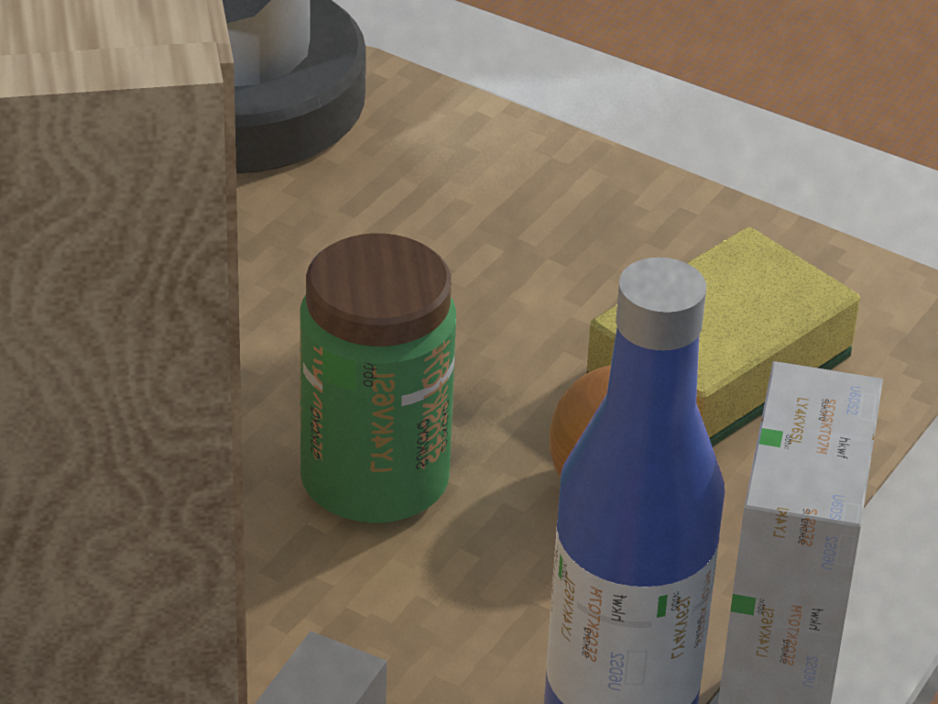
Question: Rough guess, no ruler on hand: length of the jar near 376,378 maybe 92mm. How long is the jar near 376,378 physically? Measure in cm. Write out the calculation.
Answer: Distance ~ 119.8 cm
Endpoints: (377, 234), (377, 522)
Size in pixels = 522 - 234 = 288 px
Focal length ~ 2860 px
Physical size = distance * size in pixels / focal length = 119.8 * 288 / 2860 = 12.1 cm
